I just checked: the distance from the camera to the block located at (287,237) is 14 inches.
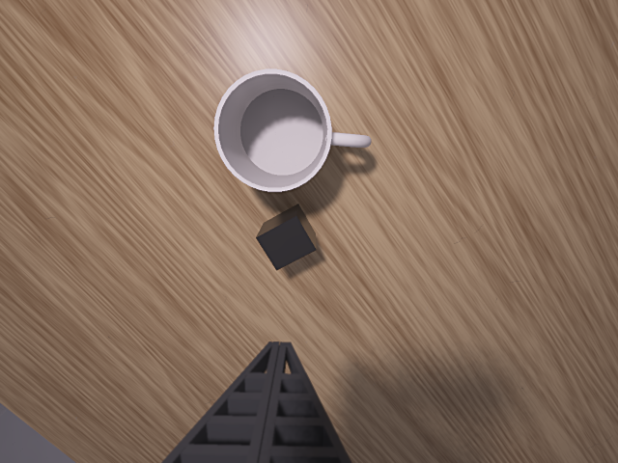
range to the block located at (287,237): 14 inches.
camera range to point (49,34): 14.1 inches.
